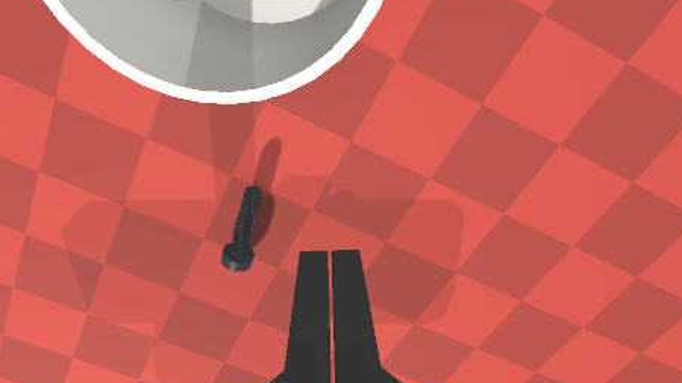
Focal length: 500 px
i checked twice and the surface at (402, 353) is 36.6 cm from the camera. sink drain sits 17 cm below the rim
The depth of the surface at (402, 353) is 36.6 cm.
